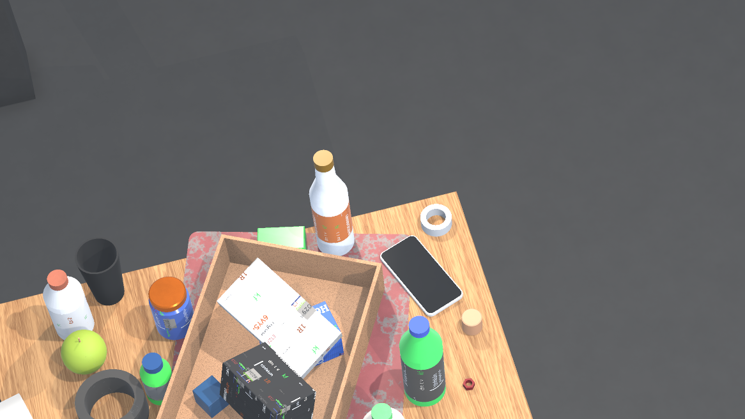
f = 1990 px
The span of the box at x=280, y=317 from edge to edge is 0.09 metres.
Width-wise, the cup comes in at 0.06 metres.
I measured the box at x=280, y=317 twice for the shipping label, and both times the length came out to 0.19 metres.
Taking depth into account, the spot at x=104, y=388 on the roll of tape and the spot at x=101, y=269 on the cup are 0.23 metres apart.
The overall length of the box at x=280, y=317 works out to 0.19 metres.
